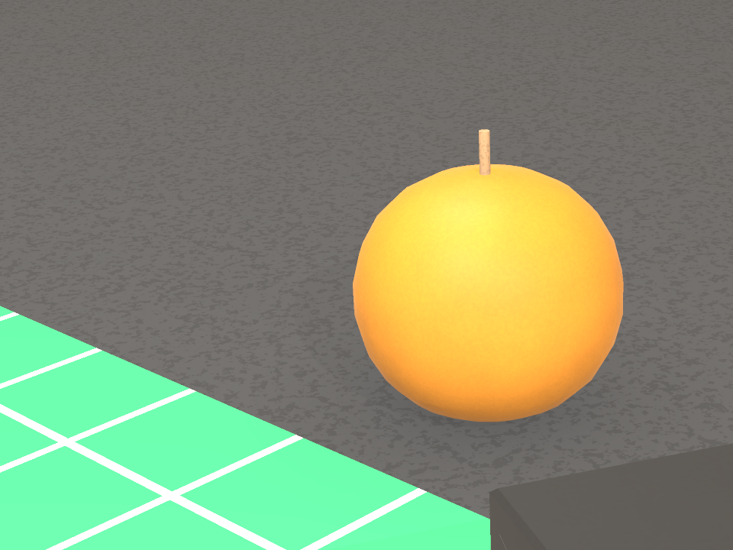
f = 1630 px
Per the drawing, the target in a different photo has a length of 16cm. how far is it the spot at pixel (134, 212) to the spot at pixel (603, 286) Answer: 22.6cm
